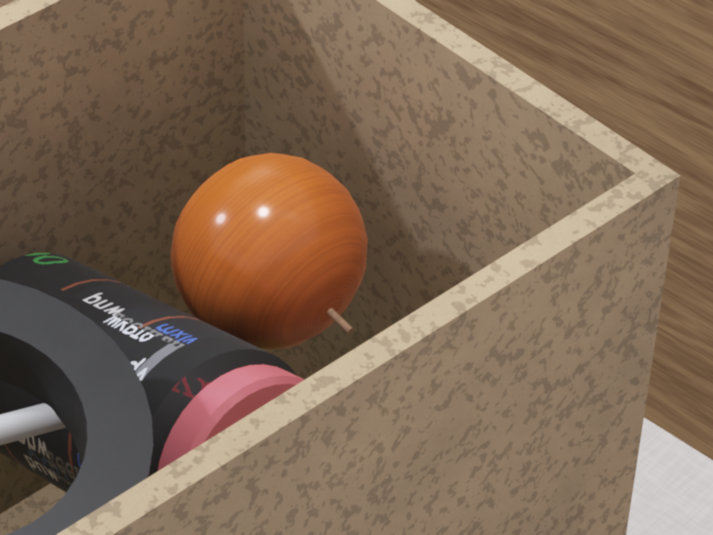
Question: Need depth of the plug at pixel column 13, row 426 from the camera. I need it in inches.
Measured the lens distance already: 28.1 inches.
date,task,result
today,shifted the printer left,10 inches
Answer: 28.1 inches.

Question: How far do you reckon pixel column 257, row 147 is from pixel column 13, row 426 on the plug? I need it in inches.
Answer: About 8 inches.

